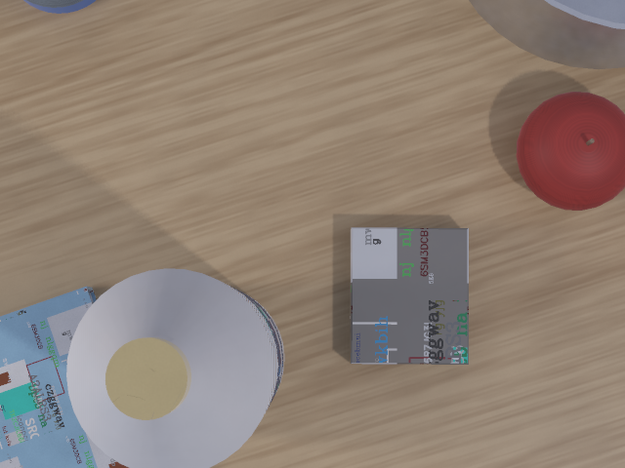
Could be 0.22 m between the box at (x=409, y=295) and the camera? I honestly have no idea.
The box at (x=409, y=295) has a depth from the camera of 0.758 m.
